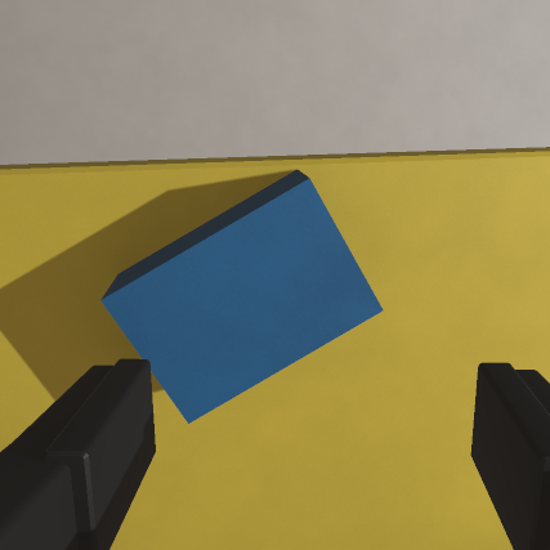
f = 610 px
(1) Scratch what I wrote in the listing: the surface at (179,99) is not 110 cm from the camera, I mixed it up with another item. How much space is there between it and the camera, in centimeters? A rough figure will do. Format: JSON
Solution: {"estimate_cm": 94}
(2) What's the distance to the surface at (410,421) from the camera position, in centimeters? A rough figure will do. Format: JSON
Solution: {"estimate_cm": 27}
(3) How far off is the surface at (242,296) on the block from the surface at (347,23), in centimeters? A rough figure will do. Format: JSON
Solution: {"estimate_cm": 83}
